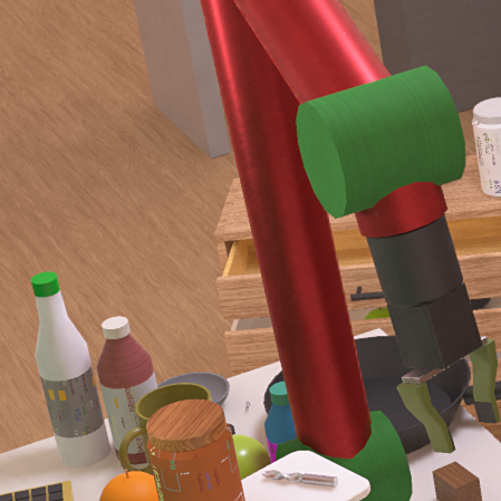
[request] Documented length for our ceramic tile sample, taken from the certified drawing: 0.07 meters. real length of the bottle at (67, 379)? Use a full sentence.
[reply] Along its longest axis, the bottle at (67, 379) measures 0.24 meters.
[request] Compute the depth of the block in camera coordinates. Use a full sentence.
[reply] The camera is separated from the block by 2.66 meters.
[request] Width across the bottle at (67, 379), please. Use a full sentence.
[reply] The bottle at (67, 379) has a width of 0.06 meters.
